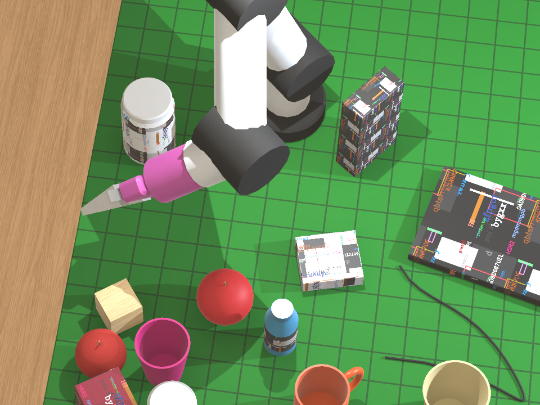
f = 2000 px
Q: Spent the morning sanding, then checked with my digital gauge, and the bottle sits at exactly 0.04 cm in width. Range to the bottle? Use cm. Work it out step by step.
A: 0.04 cm can't be right, so I'll go by the picture.
True span ≈ 4.4 cm
Edges: (264, 326), (297, 328)
Span in pixels = √((297 − 264)² + (328 − 326)²) = 33 px
Distance from the camera = focal length × true span / span in pixels = 2000 × 4.4 / 33 = 266.7 cm
